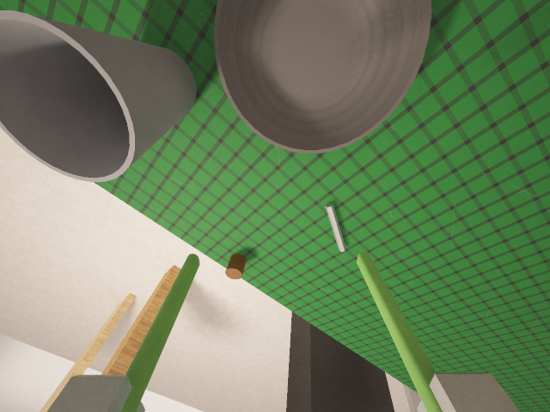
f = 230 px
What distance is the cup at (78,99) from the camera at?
Approximately 16.1 centimeters.

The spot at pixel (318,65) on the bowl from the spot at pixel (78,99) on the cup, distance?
Straight line: 17.9 centimeters.

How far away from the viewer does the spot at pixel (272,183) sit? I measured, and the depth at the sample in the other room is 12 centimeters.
25.5 centimeters.

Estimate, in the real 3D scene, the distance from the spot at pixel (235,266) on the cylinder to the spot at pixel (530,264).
Close to 36.7 centimeters.

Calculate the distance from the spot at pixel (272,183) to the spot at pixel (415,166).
They're about 14.5 centimeters apart.

